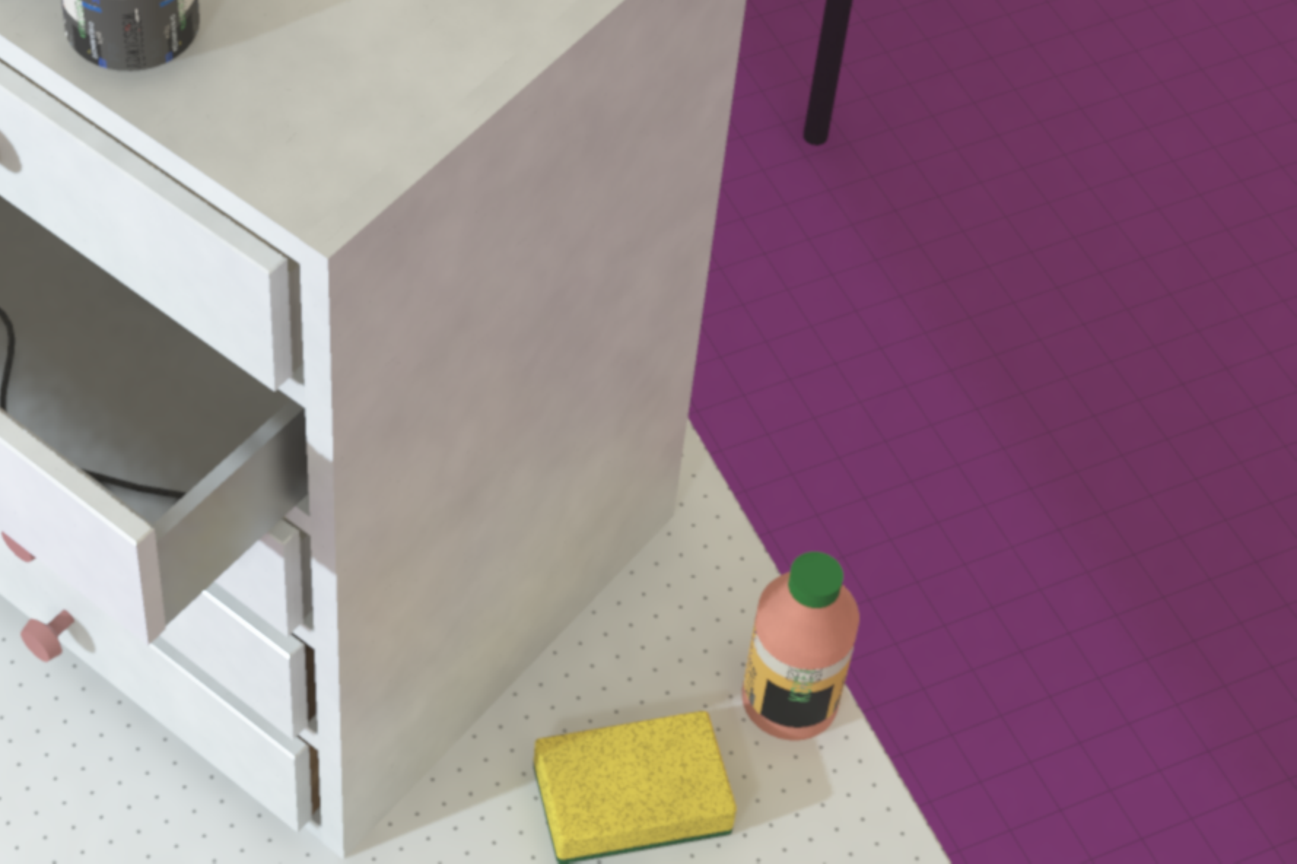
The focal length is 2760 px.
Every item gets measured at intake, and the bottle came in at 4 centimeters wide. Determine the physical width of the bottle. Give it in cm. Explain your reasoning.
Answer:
Physical size ~ 4.0 cm (from the question)
No estimate is needed, so the answer is 4.0 cm.
